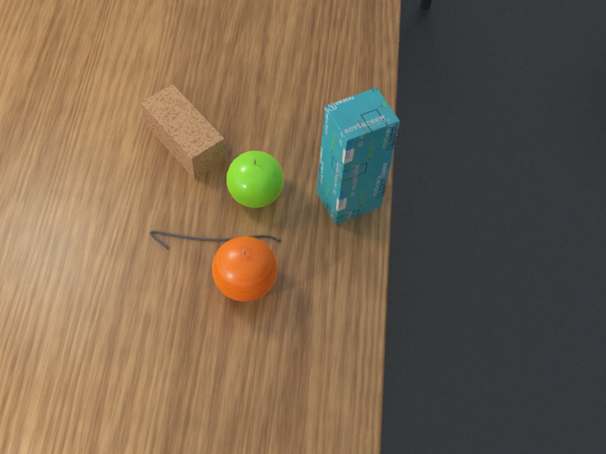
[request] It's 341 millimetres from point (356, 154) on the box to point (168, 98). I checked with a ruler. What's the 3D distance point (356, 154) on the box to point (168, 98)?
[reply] 341 millimetres
